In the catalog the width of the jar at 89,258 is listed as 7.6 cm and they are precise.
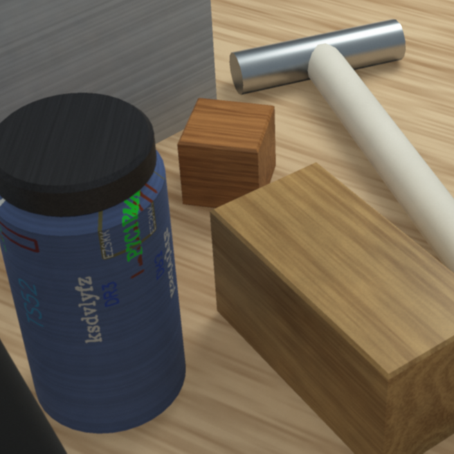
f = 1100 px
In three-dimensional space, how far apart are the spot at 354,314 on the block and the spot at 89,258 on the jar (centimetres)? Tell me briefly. Straight line: 12.6 cm.
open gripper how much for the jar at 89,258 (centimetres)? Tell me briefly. The stated value is 7.6 cm.
